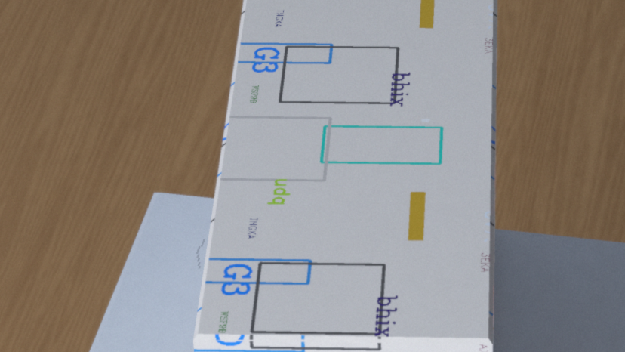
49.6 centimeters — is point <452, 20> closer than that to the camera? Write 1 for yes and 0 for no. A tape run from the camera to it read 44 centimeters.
1
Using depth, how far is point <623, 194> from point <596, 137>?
6.4 centimeters
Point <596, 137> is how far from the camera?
175.3 centimeters from the camera.
